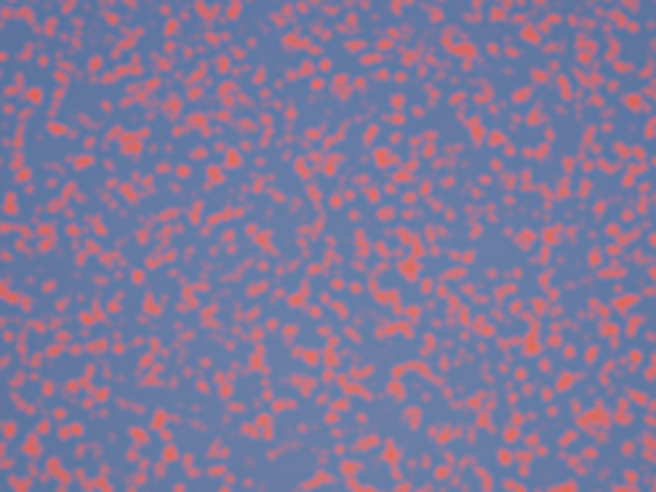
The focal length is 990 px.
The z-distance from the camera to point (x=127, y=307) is 0.19 m.
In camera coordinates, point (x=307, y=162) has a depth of 0.201 m.
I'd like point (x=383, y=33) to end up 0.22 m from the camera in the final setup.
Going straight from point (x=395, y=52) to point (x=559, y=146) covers 0.039 m.
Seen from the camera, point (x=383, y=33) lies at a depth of 0.212 m.
